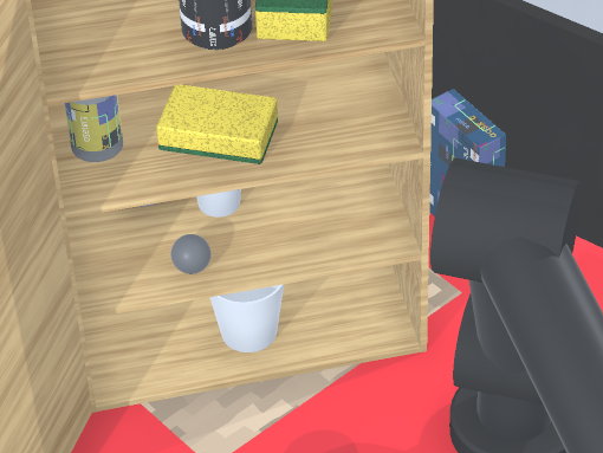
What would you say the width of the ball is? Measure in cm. 4
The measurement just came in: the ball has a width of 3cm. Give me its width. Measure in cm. 3
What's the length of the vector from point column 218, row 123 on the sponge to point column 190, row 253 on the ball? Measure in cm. 11
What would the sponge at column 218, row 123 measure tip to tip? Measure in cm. 8
